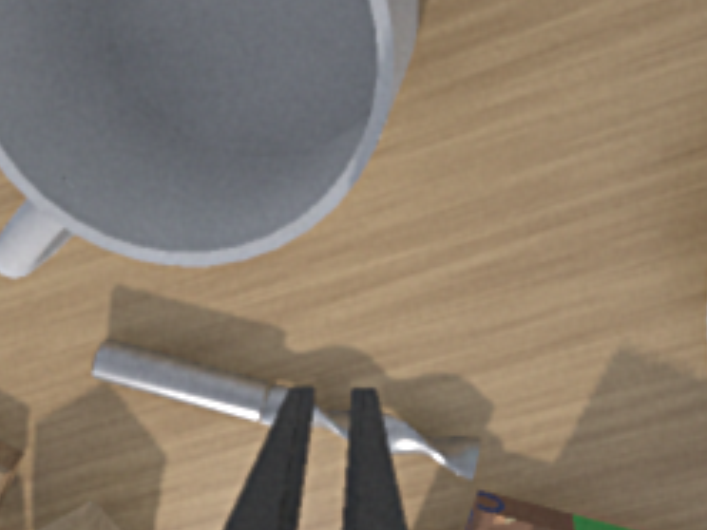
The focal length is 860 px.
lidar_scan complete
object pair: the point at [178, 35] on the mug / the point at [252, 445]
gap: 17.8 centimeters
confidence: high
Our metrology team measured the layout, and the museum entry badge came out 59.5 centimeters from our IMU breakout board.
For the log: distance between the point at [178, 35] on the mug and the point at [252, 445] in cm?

17.8 cm.

